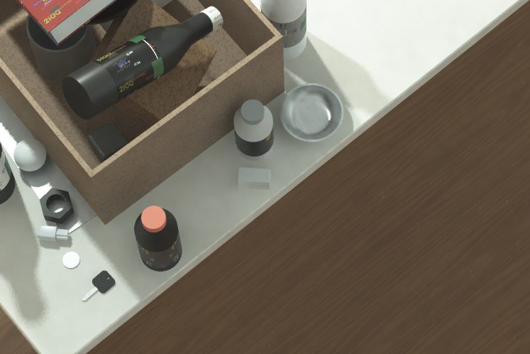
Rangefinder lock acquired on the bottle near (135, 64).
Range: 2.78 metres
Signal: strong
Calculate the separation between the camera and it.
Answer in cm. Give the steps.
Depth ≈ 278.0 cm, as given
Answer: 278.0 cm
